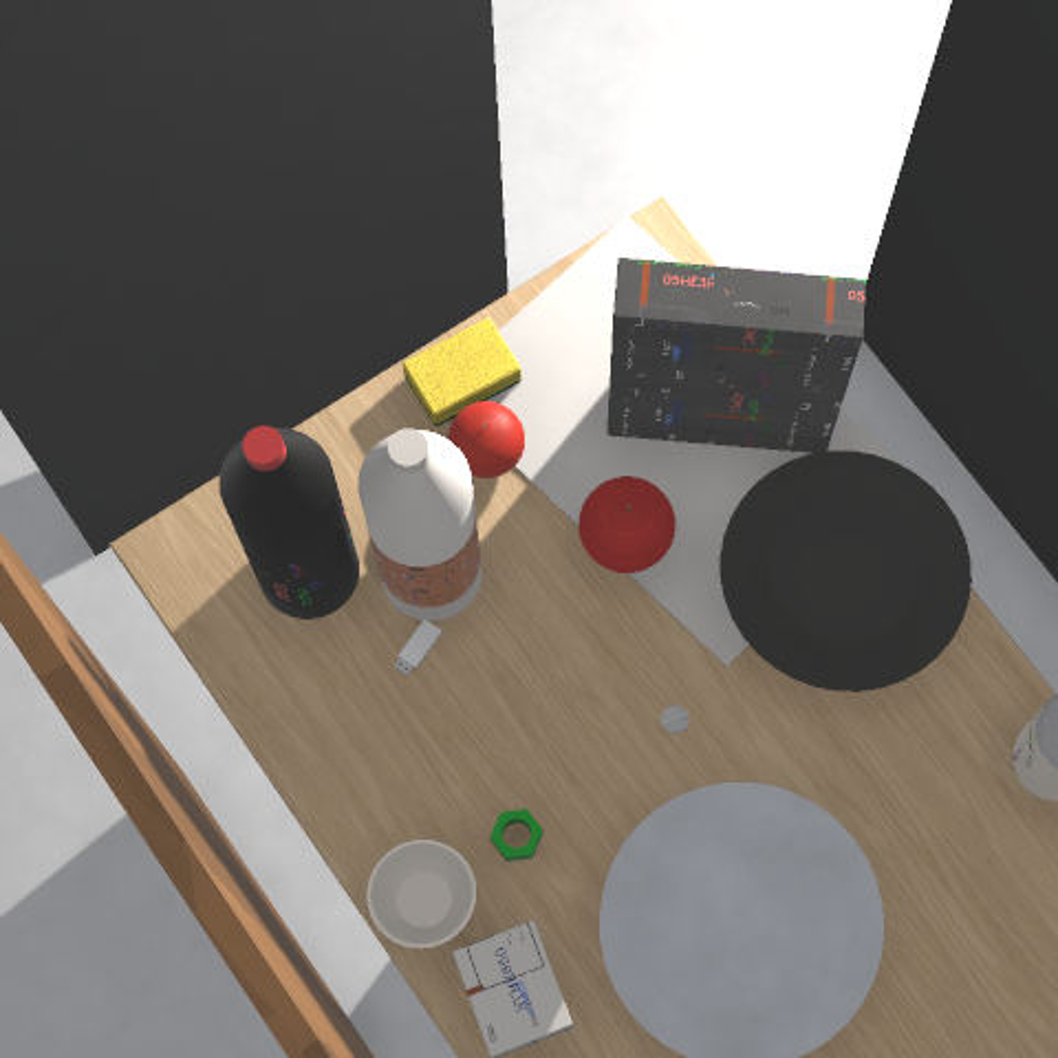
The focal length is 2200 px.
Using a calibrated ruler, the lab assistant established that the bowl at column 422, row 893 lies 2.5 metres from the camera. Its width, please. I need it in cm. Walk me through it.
Distance = 250.0 cm (your figure)
Edge pixels: (369, 893), (474, 893)
Span in the image = 474 - 369 = 105 px
True span = distance * span in the image / focal length = 250.0 * 105 / 2200 = 11.9 cm
